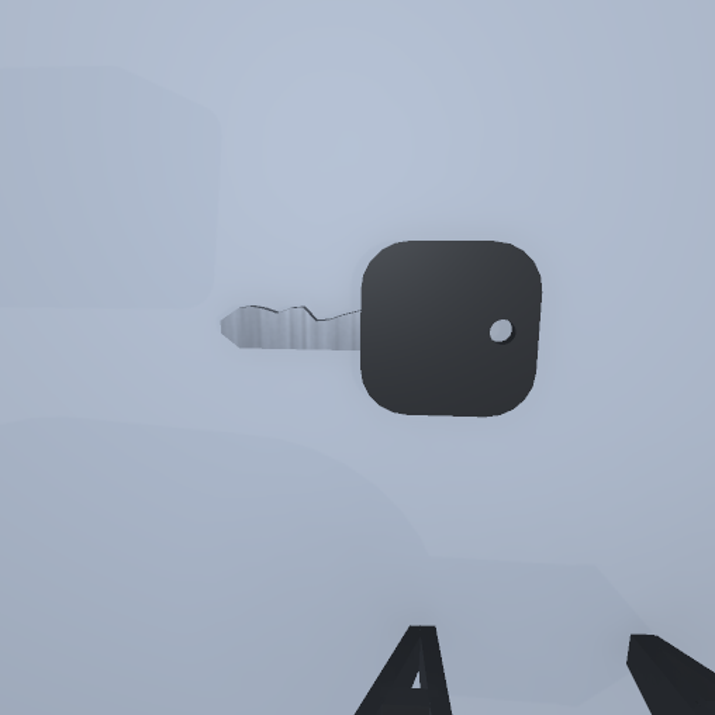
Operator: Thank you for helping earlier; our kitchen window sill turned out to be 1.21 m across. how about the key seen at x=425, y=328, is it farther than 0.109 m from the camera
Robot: Nope
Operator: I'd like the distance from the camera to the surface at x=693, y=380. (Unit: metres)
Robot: 0.079 m
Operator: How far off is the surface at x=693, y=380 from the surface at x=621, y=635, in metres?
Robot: 0.048 m
